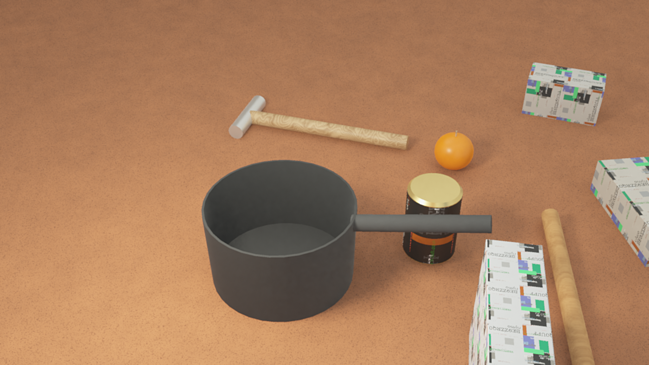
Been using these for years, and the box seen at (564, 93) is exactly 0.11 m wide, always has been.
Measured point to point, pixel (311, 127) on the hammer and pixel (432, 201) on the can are 0.316 m apart.
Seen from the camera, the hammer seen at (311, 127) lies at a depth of 1.038 m.
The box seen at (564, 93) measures 0.11 m across.
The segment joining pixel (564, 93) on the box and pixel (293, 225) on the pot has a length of 0.475 m.
